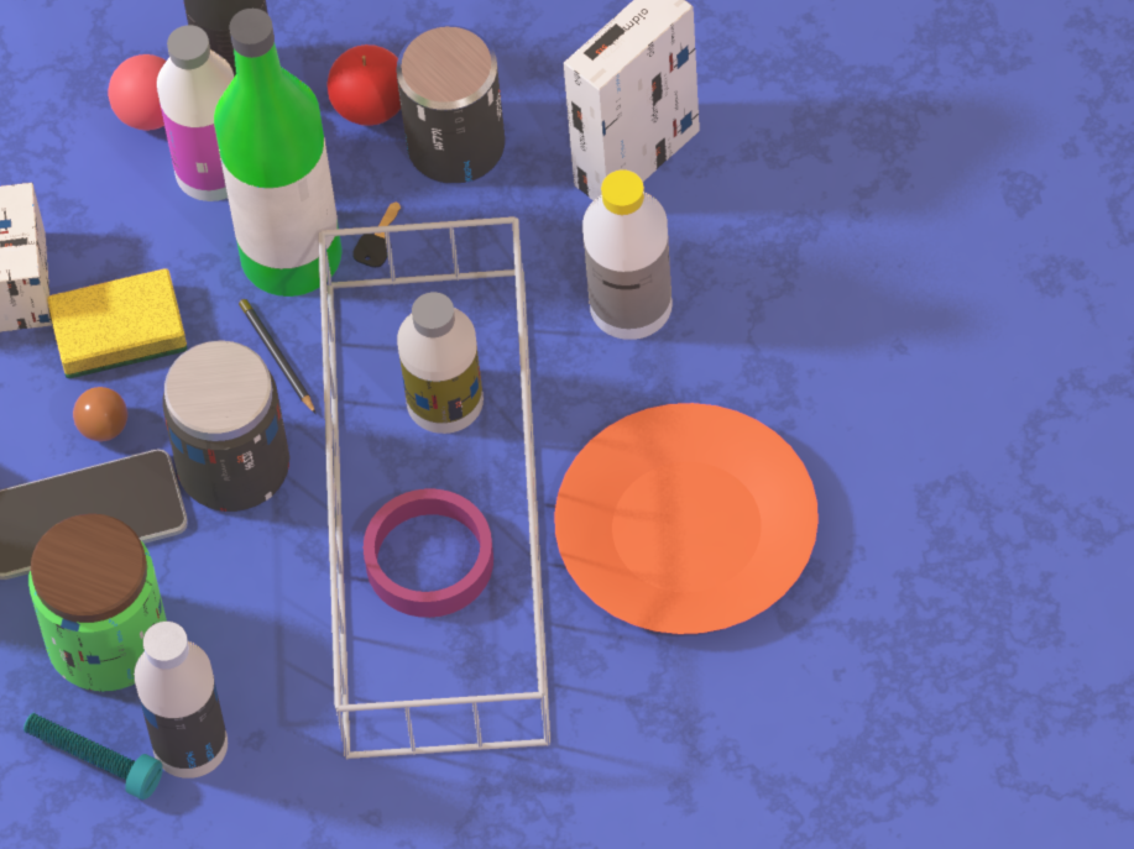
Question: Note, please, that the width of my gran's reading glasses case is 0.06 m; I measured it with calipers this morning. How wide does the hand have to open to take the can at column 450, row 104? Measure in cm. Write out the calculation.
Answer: Depth ≈ 400.0 cm
Endpoints: (402, 110), (500, 99)
Span in the image = √((500 - 402)² + (110 - 99)²) = 99 px
Focal length ≈ 5460 px
Actual span = depth × span in the image / focal length = 400.0 × 99 / 5460 = 7.3 cm
